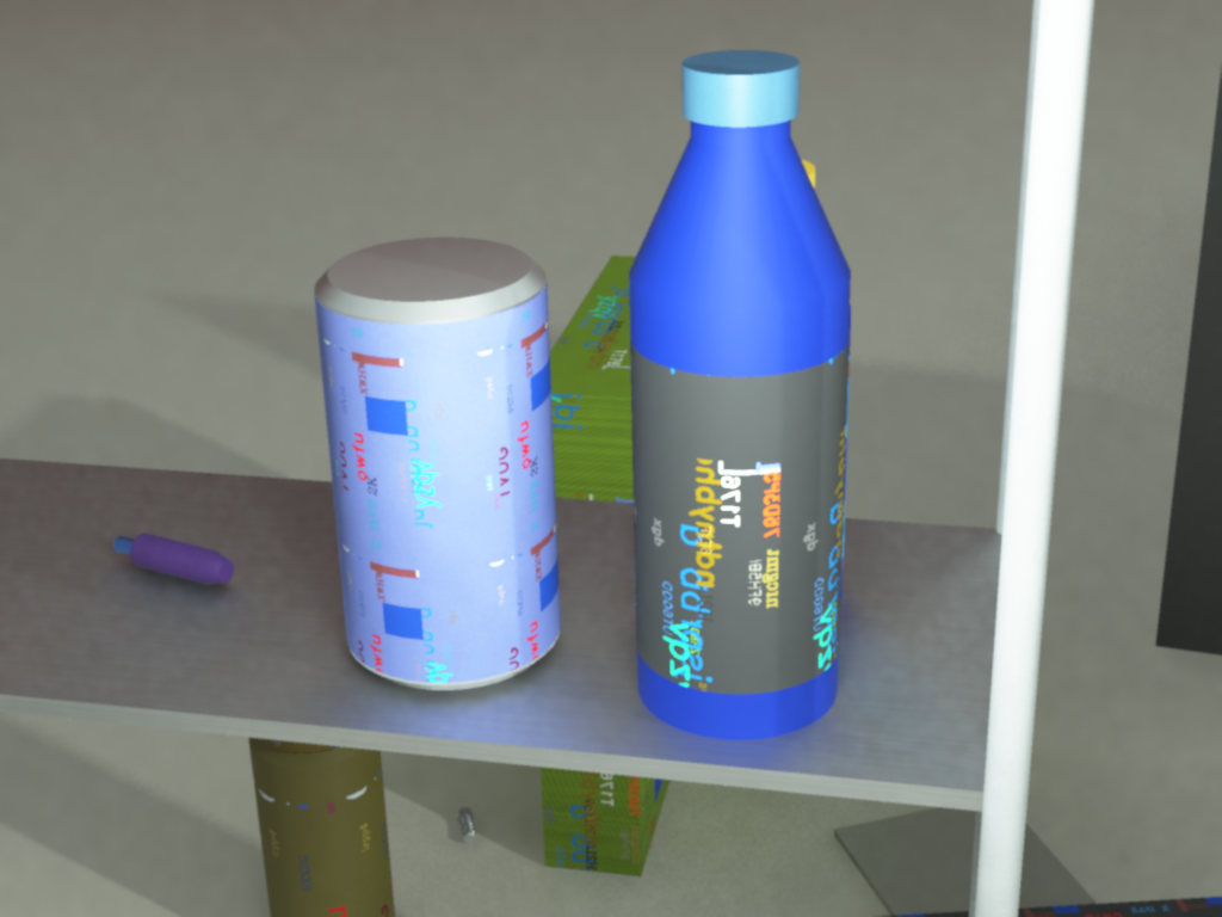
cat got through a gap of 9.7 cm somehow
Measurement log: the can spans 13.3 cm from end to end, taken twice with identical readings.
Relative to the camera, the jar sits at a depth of 86.4 cm.
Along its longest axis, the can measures 13.3 cm.
